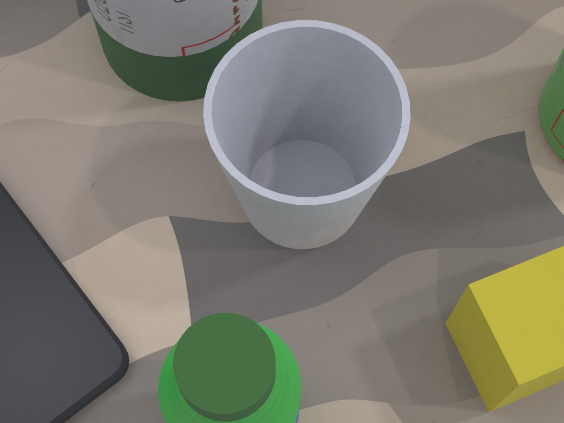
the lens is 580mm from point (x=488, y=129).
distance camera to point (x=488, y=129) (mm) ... 580
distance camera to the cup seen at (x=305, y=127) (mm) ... 560
